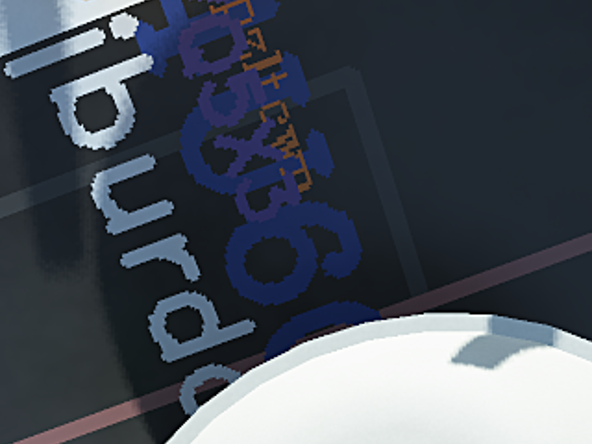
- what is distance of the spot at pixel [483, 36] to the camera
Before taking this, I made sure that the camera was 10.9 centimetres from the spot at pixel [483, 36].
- 10.9 centimetres
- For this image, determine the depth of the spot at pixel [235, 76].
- around 10.5 centimetres
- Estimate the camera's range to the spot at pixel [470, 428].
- around 12 centimetres
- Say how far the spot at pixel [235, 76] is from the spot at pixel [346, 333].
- around 3.9 centimetres
